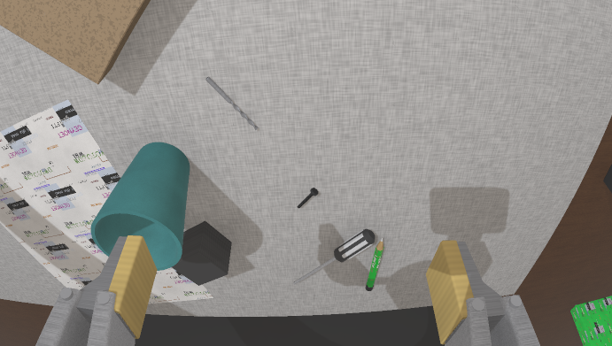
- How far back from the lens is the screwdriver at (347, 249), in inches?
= 14.5
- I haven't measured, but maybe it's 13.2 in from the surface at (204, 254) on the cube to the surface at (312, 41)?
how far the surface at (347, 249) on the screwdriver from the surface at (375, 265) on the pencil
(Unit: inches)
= 2
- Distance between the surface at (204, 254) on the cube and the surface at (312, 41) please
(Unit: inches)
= 8.1
